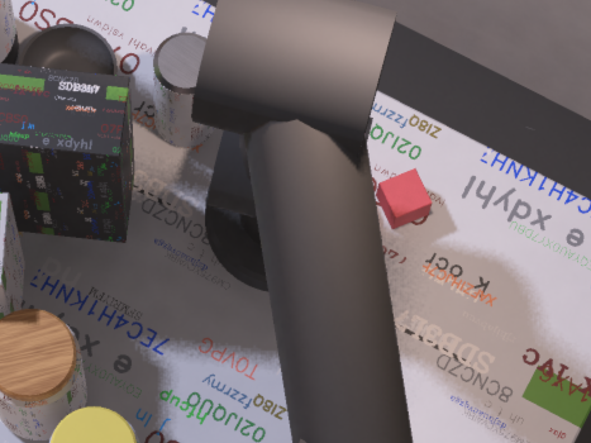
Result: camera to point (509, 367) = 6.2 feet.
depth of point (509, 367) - 6.2 feet
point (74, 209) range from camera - 6 feet
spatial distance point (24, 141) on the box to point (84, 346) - 0.8 feet
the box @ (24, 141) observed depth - 5.5 feet
